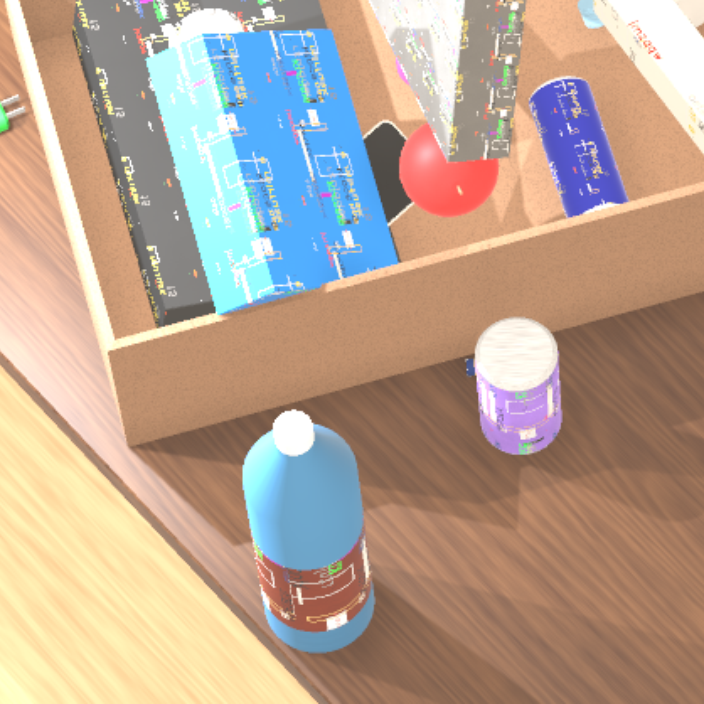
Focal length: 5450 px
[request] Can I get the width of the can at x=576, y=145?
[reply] ~0.05 m
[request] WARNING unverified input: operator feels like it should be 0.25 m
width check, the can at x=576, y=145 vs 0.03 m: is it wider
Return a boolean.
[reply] True
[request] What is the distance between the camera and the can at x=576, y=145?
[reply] ~4.49 m
